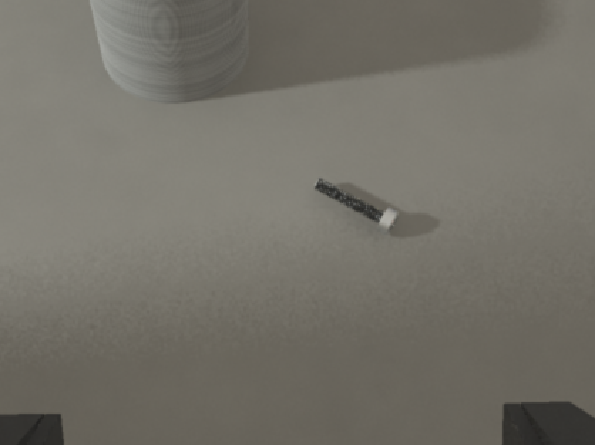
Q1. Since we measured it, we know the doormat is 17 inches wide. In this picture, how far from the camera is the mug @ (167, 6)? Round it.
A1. approximately 12 inches

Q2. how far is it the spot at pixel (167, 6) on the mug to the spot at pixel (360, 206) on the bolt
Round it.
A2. approximately 5 inches

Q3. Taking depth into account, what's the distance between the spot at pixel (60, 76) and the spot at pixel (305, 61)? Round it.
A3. approximately 5 inches

